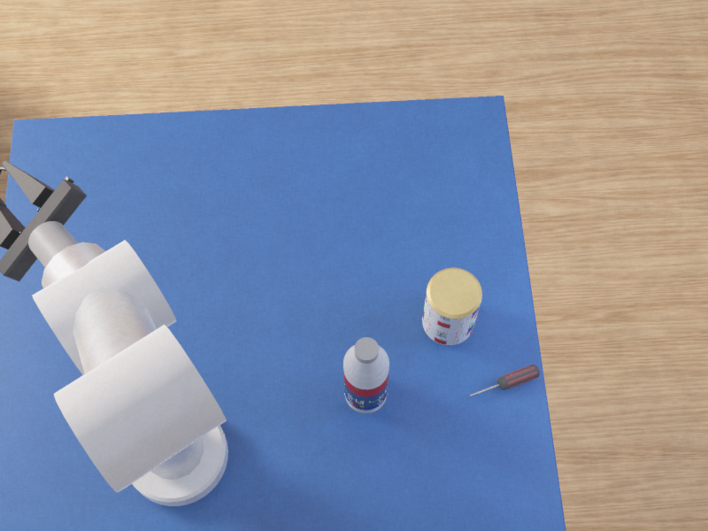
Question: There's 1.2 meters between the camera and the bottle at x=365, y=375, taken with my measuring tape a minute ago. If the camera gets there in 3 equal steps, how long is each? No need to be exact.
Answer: 0.4 meters

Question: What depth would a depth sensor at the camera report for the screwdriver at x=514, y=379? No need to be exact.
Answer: 1.32 meters

